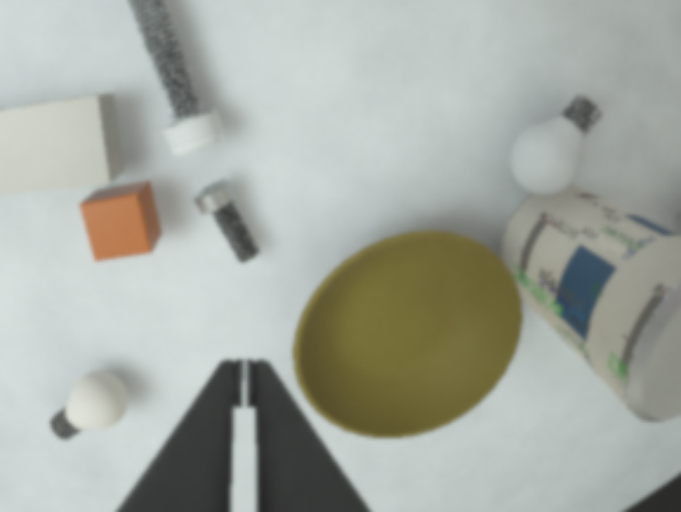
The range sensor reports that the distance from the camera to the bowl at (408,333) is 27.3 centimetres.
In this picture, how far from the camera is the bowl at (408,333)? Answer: 27.3 centimetres
